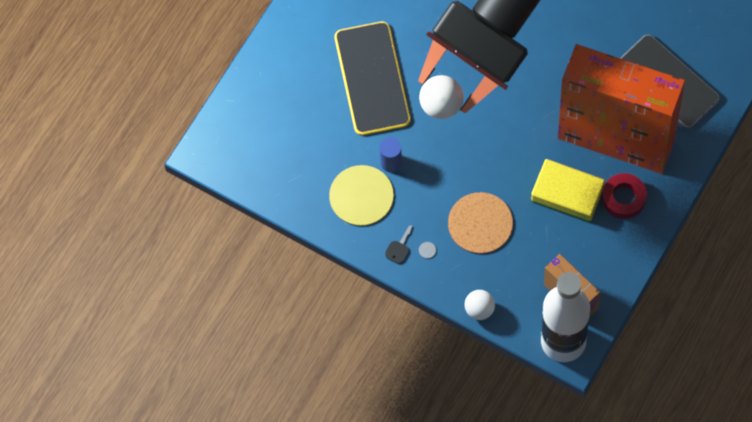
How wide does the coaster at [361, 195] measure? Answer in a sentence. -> The width across the coaster at [361, 195] works out to 0.08m.
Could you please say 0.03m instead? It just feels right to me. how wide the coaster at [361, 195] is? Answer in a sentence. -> Width-wise, the coaster at [361, 195] comes in at 0.08m.
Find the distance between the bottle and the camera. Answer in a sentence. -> The bottle has a depth from the camera of 3.53m.
